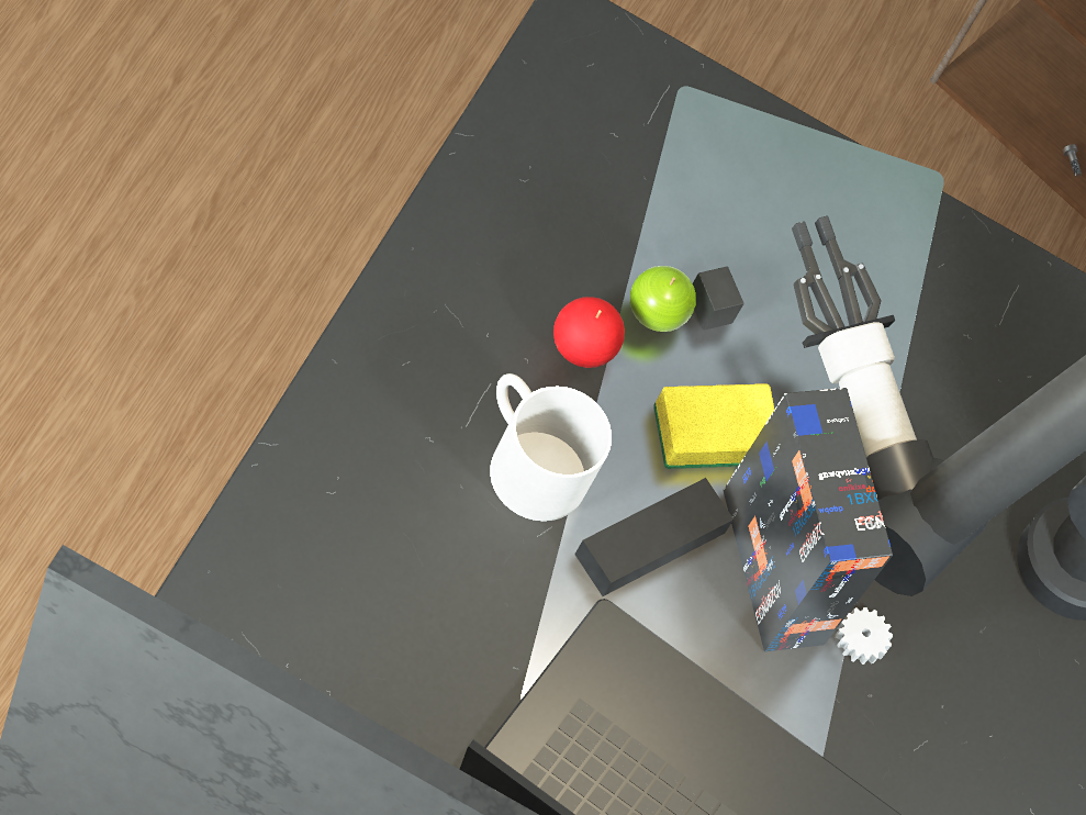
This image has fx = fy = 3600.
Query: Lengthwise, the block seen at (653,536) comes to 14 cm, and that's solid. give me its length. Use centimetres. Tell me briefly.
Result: 14 cm end to end.
